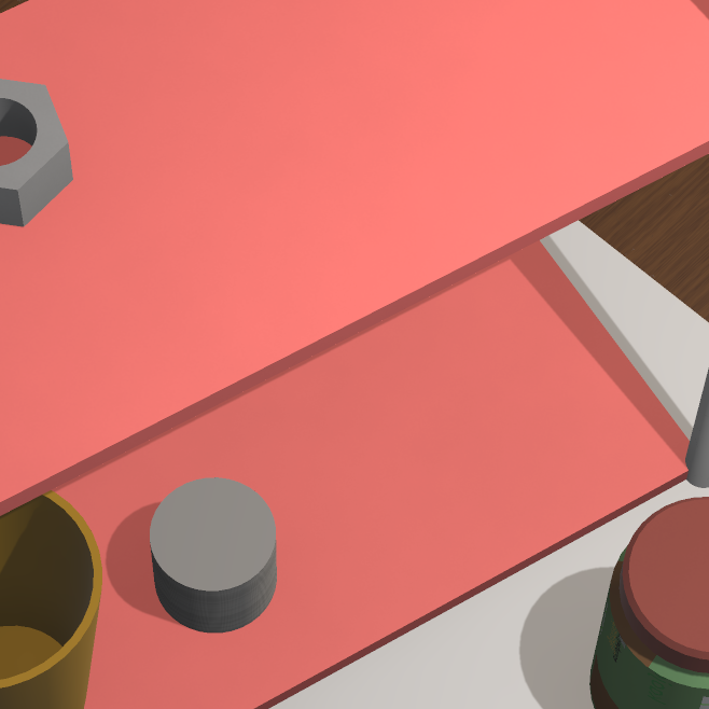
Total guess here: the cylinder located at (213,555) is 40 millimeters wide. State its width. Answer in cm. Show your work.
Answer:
Depth ≈ 100.0 cm
Opposite edges: (152, 557), (276, 553)
Size in pixels = √((276 - 152)² + (557 - 553)²) = 124 px
Focal length ≈ 2730 px
True size = depth × size in pixels / focal length = 100.0 × 124 / 2730 = 4.5 cm
